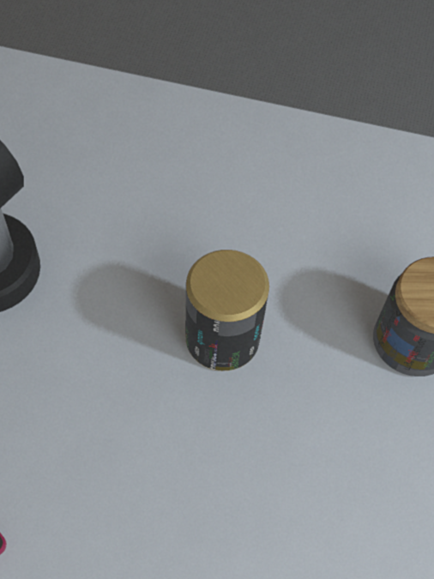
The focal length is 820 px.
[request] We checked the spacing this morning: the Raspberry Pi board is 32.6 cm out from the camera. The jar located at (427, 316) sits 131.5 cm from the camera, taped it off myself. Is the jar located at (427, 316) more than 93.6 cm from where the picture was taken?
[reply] Yes.
